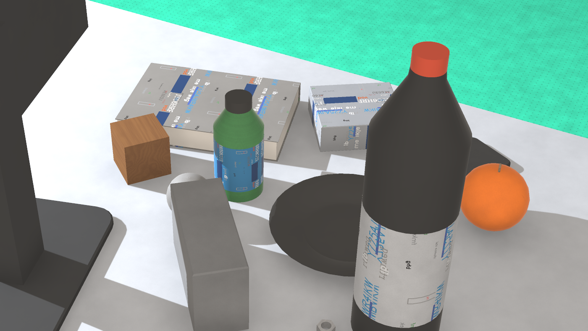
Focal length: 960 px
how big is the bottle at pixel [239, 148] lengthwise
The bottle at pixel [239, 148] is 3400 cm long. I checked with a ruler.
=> I think there's been a mix-up: it looks like 13.3 cm, not 3400 cm.
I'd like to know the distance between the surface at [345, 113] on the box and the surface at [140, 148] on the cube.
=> The distance is about 25.9 cm.
